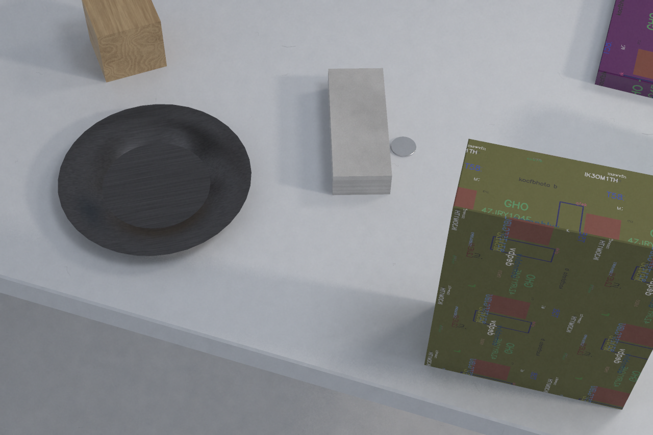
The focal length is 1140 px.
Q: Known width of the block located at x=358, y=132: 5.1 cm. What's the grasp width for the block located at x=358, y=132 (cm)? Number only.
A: 5.1
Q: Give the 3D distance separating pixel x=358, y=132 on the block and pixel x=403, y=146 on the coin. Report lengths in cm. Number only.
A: 4.8
